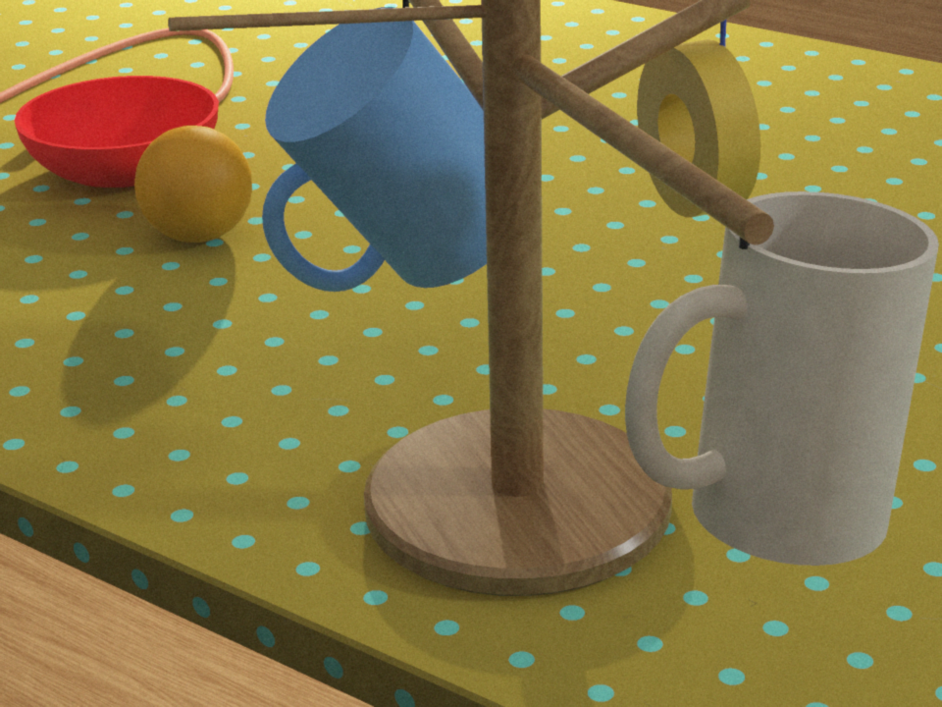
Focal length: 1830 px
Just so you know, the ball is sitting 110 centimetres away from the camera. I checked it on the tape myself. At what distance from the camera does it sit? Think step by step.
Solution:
Distance from the camera = 110.0 cm, as given
Answer: 110.0 cm
